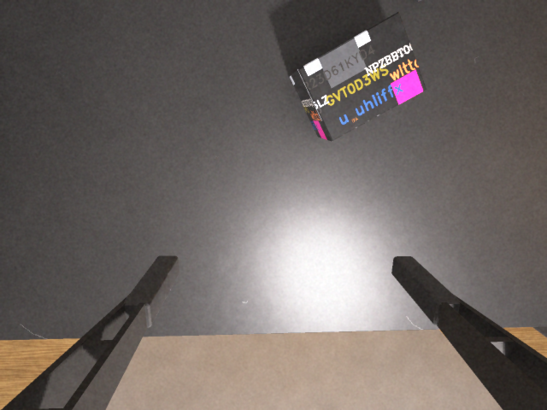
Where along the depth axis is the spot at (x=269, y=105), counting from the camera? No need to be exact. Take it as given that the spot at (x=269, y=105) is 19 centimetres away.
19 centimetres.
